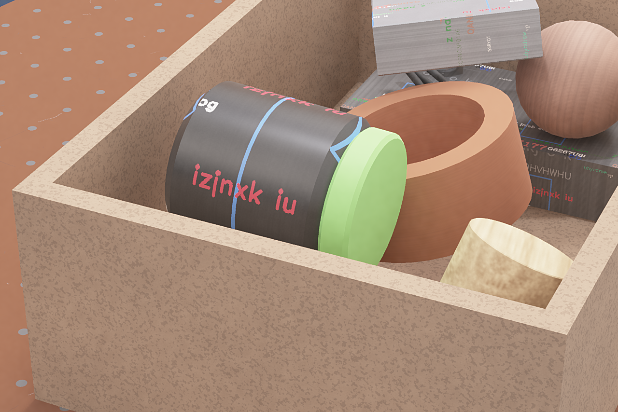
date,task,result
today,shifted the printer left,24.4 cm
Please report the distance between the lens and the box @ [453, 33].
88.6 cm
